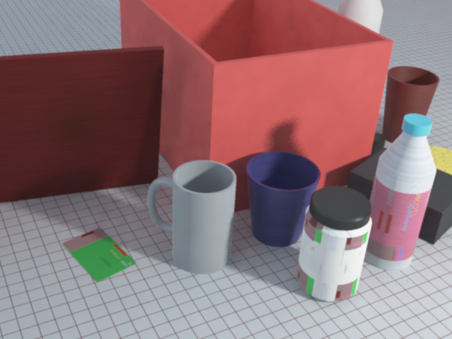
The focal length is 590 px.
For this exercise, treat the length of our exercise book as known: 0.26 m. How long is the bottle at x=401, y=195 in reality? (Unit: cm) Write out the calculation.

Depth ≈ 67.9 cm
Opposite edges: (381, 269), (420, 114)
Apparent size = √((420 − 381)² + (269 − 114)²) = 160 px
Real size = depth × apparent size ÷ focal length = 67.9 × 160 ÷ 590 = 18.4 cm
